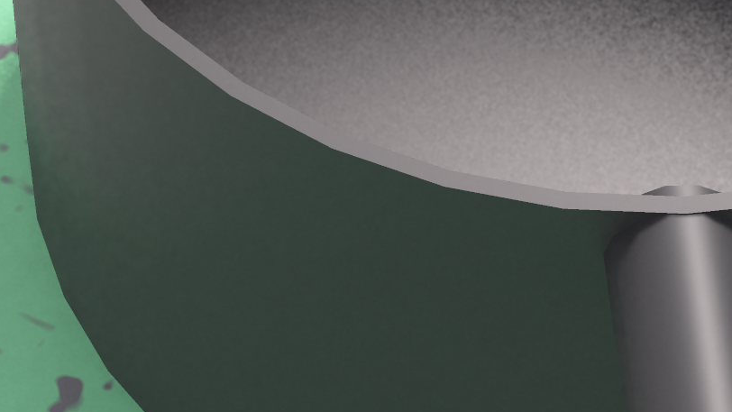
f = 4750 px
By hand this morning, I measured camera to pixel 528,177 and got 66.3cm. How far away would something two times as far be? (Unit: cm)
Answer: 132.6
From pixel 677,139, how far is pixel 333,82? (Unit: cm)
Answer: 4.9
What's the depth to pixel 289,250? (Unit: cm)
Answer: 57.8
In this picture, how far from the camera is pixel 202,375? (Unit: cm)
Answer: 61.8
